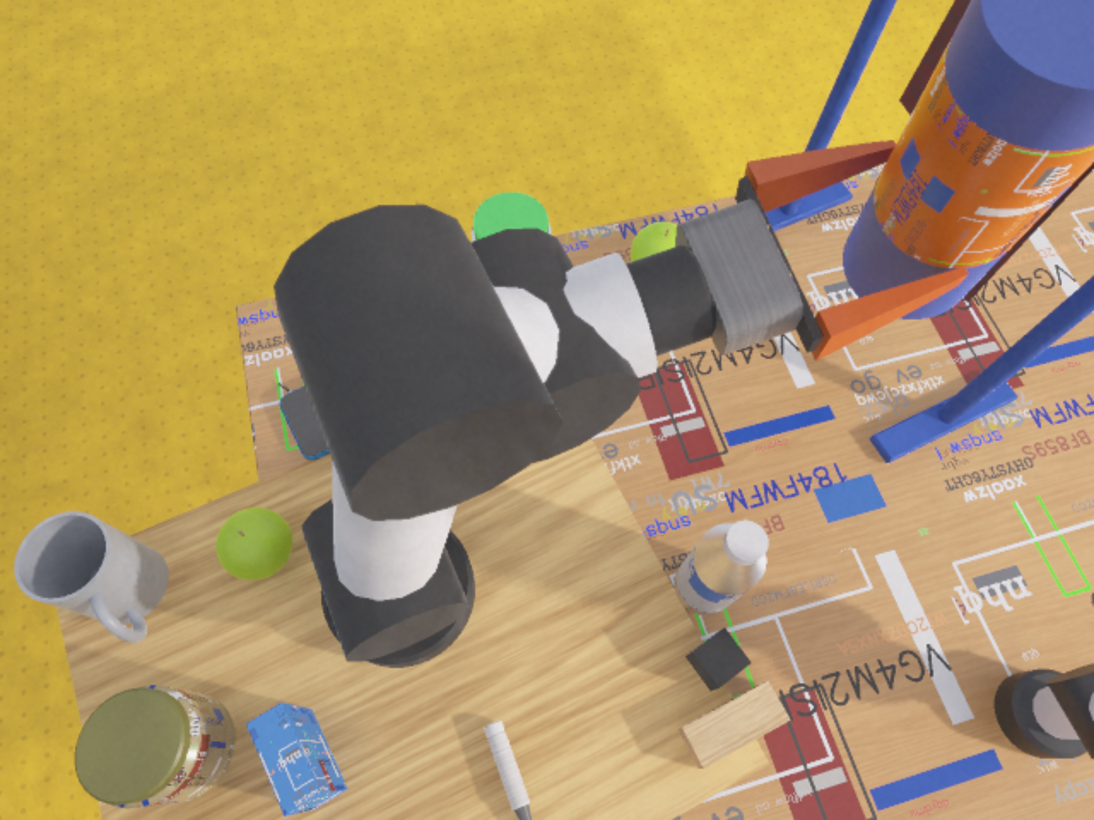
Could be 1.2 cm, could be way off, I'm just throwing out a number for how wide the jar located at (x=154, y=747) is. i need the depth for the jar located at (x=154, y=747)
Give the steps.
Real span: about 11.3 cm
Endpoints: (76, 746), (233, 746)
Apparent span = 233 - 76 = 157 px
Focal length: about 760 px
Depth = focal length * real span / apparent span = 760 * 11.3 / 157 = 54.7 cm
